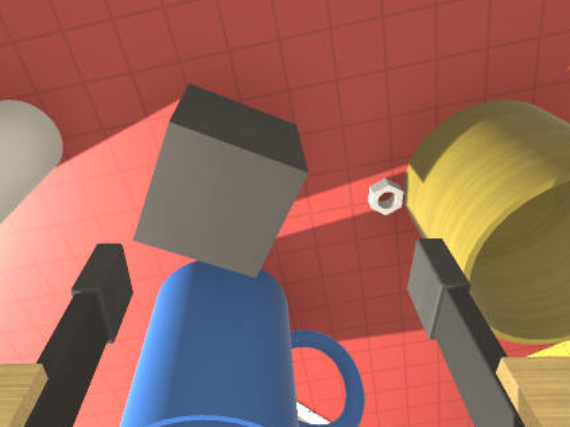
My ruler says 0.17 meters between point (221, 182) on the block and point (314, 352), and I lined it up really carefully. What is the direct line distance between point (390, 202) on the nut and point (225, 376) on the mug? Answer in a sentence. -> I get 0.119 meters.
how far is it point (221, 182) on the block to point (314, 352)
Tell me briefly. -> Straight line: 0.17 meters.
